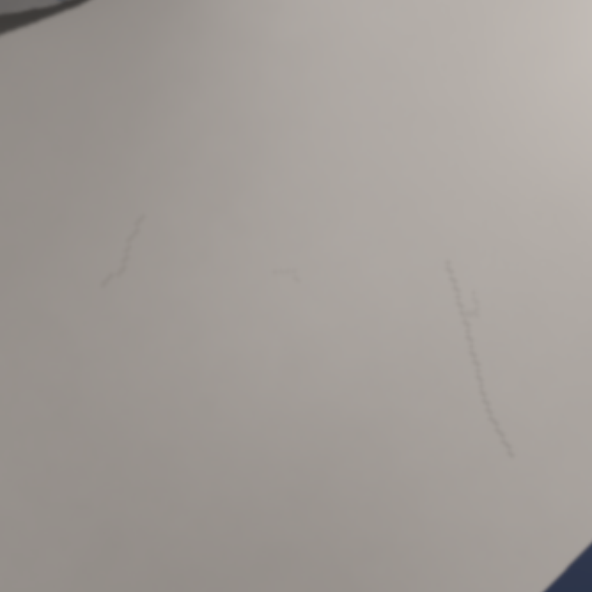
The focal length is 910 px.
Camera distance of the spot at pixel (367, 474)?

11.8 centimeters

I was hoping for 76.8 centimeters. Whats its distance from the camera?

11.8 centimeters

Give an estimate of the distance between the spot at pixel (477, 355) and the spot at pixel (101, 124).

5.5 centimeters

